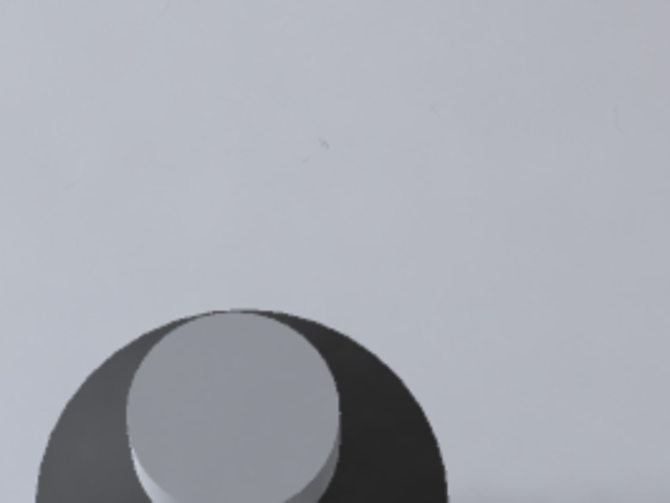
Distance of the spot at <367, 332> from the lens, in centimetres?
Around 66.4 centimeters
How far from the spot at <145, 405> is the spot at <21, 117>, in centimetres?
Around 18.6 centimeters
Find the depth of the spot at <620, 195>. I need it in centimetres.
Around 67.3 centimeters
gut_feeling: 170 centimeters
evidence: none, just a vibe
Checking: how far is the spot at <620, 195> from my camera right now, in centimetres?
Around 67.3 centimeters
